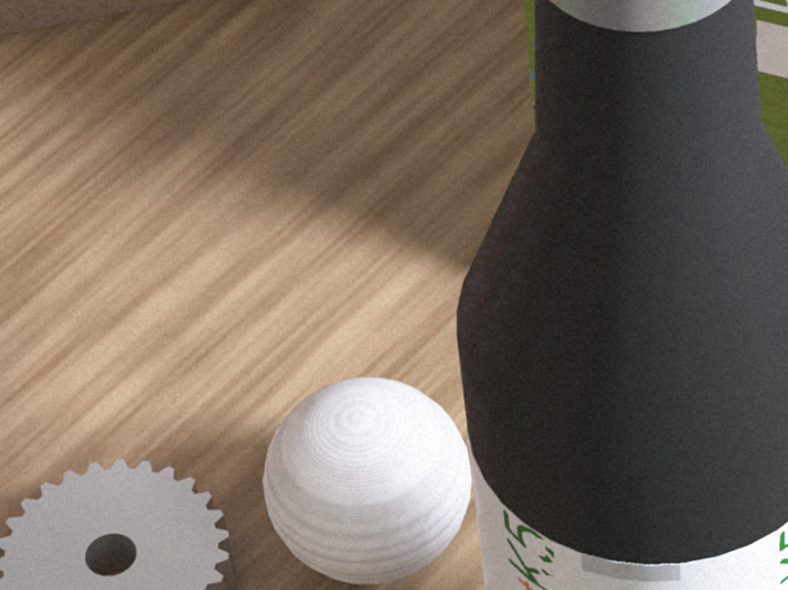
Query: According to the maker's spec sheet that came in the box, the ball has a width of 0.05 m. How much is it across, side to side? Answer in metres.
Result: Measured across, the ball comes to 0.05 m.
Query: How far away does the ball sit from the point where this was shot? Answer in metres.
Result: Seen from the camera, the ball lies at a depth of 0.73 m.
